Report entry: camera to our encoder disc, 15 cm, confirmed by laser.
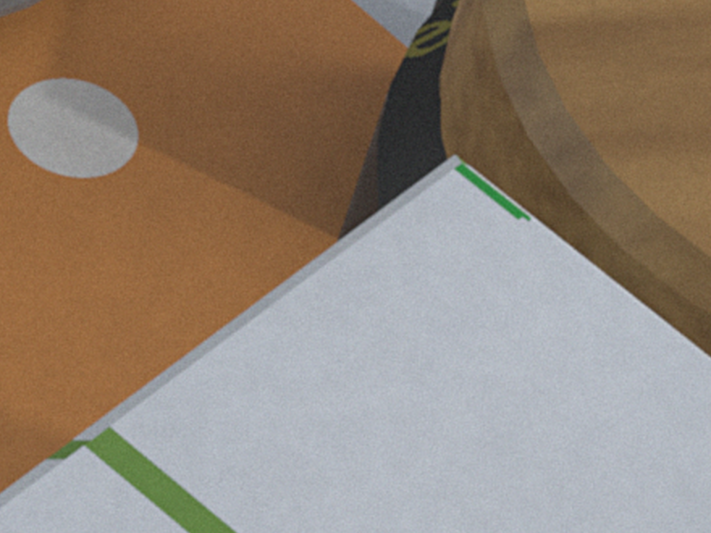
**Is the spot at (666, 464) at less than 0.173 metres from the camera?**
no

